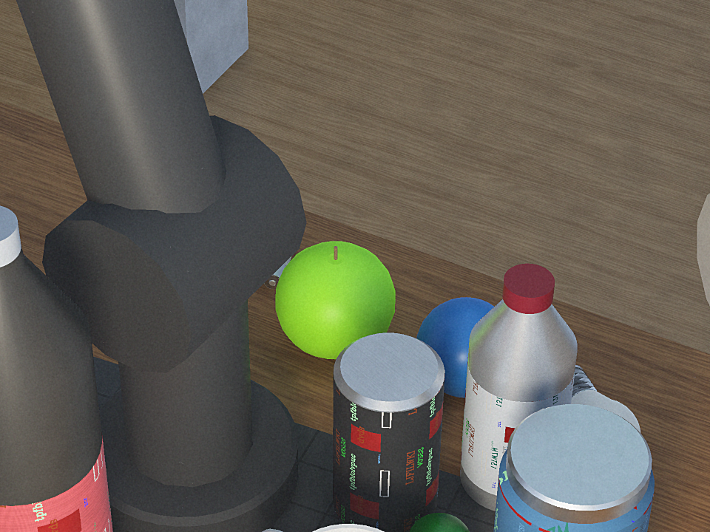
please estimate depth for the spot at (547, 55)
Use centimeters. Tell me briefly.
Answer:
285.1 centimeters from the camera.
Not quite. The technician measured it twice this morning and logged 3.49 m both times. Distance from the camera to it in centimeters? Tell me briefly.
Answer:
The camera is 349 centimeters from the spot at (547, 55).
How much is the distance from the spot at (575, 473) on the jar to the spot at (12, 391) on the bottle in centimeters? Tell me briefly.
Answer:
I get 38.6 centimeters.
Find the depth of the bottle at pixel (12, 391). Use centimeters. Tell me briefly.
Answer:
117.2 centimeters from the camera.
